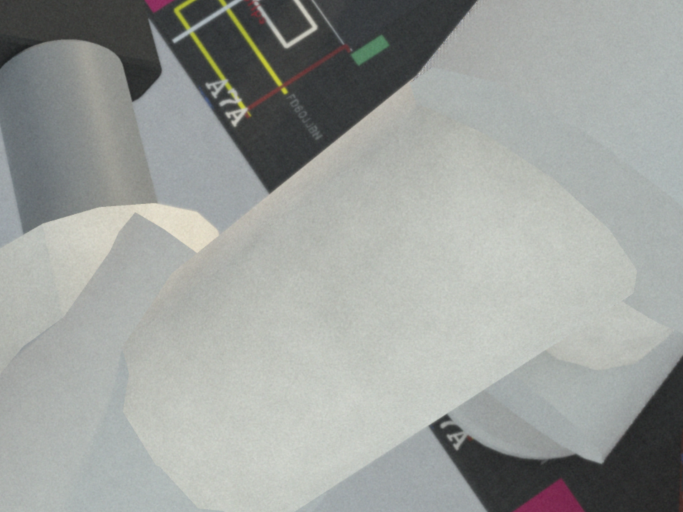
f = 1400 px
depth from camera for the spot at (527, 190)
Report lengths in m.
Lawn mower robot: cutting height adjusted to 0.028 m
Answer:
0.334 m
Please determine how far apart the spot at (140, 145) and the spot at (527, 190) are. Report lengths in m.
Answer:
0.196 m
